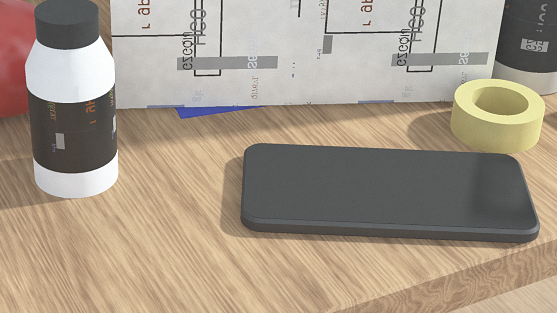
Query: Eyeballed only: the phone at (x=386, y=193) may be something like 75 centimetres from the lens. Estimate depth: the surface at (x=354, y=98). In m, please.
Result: 0.628
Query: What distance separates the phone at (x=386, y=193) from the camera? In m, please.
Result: 0.544
